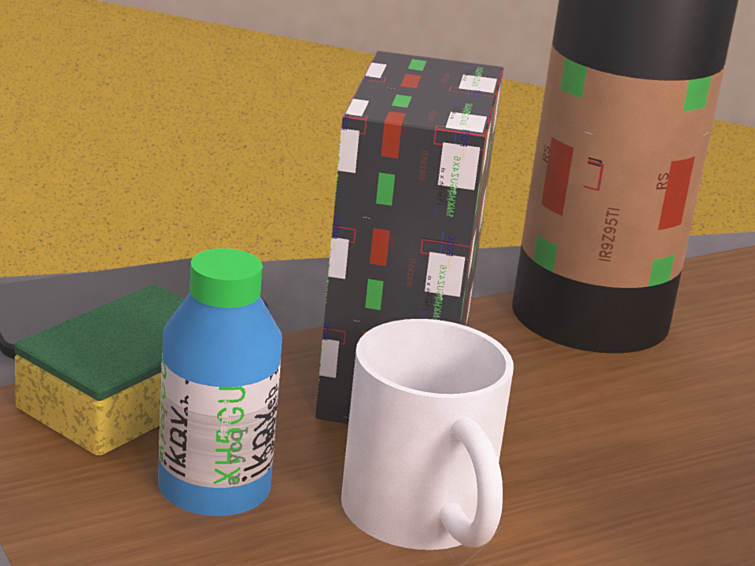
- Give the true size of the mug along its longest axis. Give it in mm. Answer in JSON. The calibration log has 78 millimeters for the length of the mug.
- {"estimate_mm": 78}
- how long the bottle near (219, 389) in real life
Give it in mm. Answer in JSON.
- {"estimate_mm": 91}
